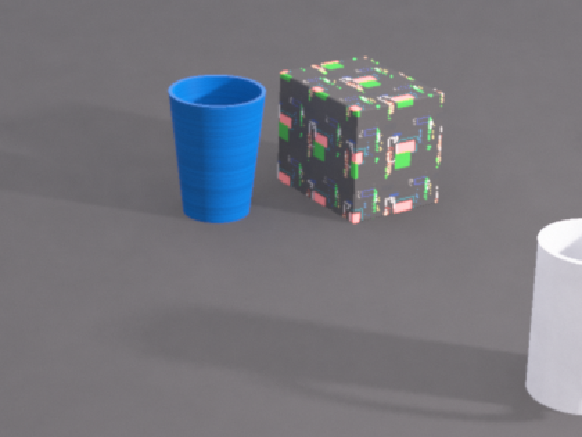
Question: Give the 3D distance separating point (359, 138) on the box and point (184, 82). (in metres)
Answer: 0.15

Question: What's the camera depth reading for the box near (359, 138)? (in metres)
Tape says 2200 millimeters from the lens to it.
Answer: 2.2

